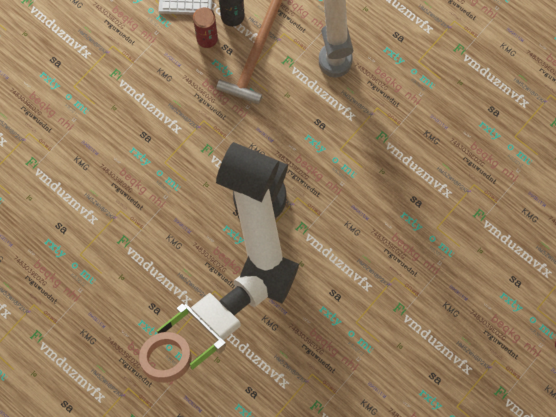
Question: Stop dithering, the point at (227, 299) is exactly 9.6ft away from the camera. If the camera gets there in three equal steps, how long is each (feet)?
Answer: It works out to 3.2ft.

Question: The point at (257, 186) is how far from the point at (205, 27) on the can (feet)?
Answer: Straight line: 1.9ft.

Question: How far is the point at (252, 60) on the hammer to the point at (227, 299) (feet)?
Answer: Straight line: 2.3ft.

